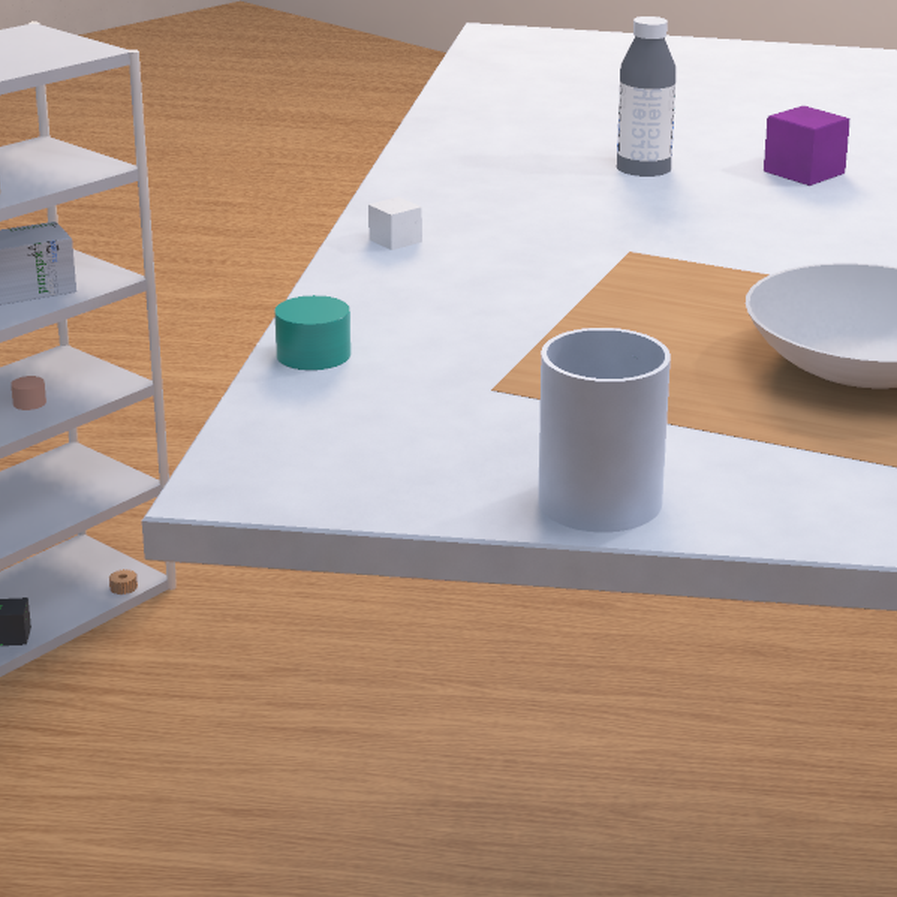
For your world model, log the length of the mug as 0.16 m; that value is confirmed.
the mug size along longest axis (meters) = 0.16
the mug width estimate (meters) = 0.095
